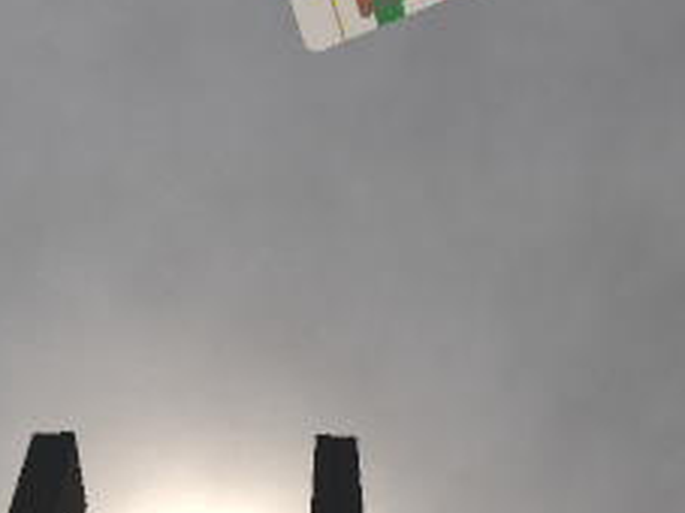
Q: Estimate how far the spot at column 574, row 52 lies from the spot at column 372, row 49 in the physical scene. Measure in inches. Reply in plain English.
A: 2 inches or so.
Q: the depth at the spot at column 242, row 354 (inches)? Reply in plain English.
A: Around 7.3 inches.
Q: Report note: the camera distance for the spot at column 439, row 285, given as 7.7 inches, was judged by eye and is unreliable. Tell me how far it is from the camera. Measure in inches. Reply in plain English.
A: Approximately 7.8 inches.
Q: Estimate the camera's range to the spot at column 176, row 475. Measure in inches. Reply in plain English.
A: Roughly 7.3 inches.
